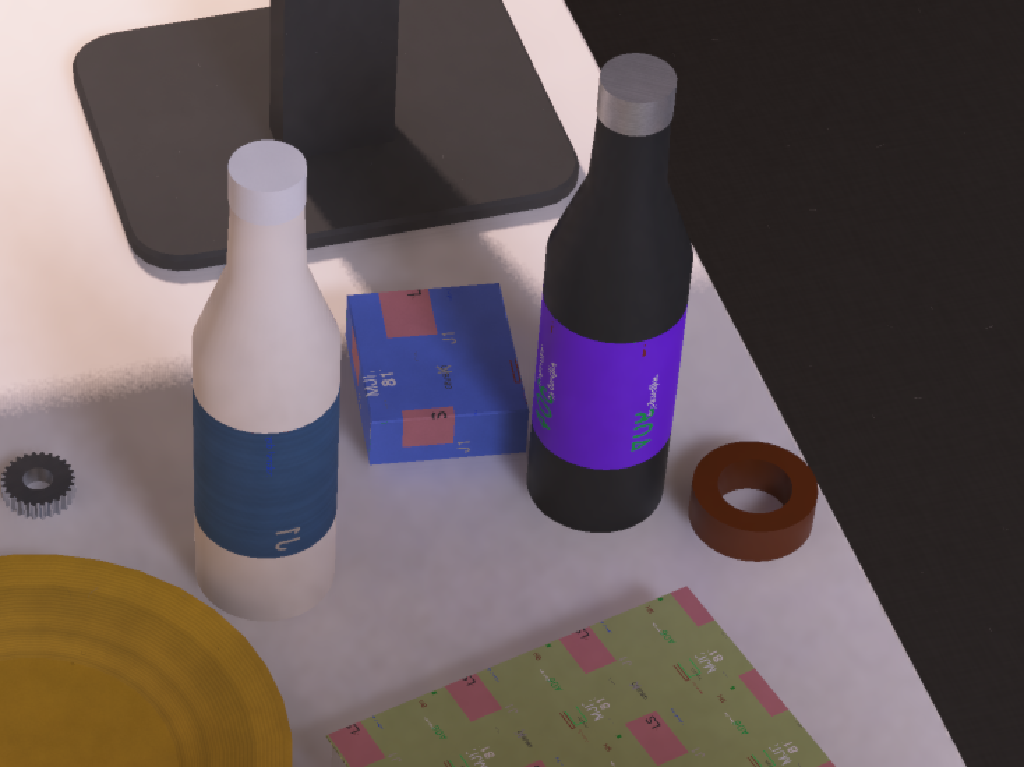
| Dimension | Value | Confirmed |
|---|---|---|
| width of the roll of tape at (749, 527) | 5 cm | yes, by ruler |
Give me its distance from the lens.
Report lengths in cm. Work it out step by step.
Actual size ≈ 5.0 cm, as given
Endpoints: (690, 491), (814, 511)
Size in pixels = √((814 - 690)² + (511 - 491)²) = 126 px
Focal length ≈ 3490 px
Depth = focal length × actual size / size in pixels = 3490 × 5.0 / 126 = 138.5 cm
